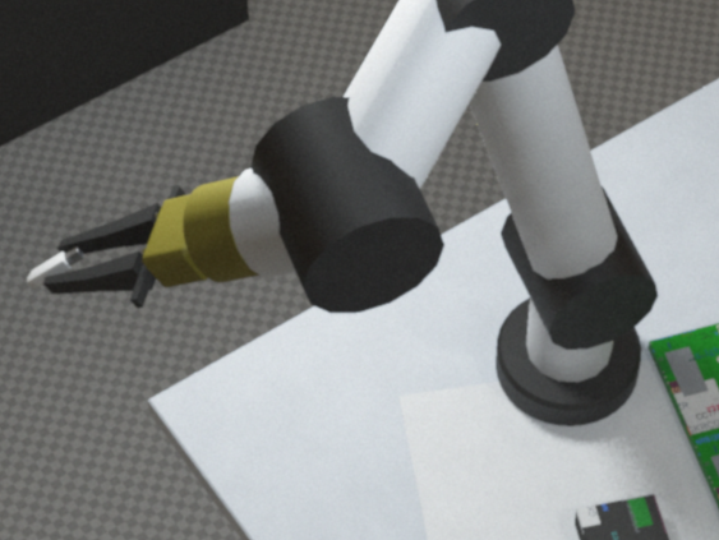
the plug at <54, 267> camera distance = 162 cm.
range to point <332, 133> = 147 cm.
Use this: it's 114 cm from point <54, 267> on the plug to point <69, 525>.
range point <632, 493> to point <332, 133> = 57 cm.
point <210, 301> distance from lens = 277 cm.
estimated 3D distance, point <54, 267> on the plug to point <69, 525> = 114 cm.
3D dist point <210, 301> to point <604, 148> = 88 cm.
